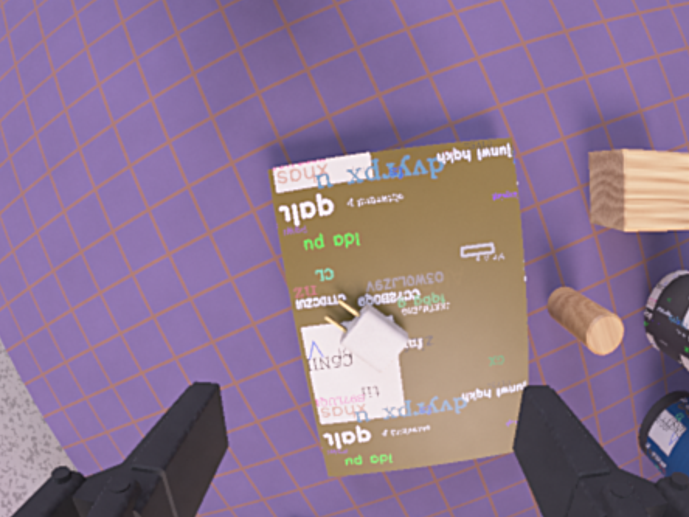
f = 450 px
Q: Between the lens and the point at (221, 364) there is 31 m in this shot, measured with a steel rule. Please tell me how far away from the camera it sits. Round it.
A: It looks closer to 31 cm, so I'd double-check that 31 m.
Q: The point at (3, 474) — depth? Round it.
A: 31 cm.
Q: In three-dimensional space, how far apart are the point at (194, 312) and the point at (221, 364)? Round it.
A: 4 cm.
